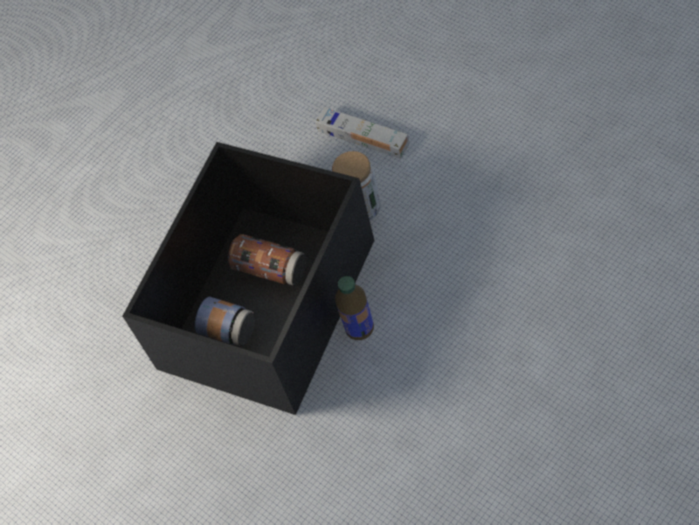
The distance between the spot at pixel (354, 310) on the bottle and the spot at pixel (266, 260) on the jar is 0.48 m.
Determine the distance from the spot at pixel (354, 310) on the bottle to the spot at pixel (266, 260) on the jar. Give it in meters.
0.48 m
